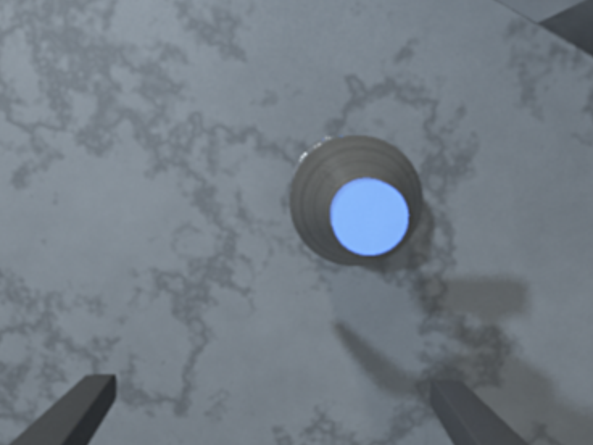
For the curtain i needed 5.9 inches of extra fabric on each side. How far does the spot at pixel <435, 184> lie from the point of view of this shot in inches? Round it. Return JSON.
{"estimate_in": 14}
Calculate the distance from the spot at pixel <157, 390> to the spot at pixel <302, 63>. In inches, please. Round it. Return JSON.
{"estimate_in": 11}
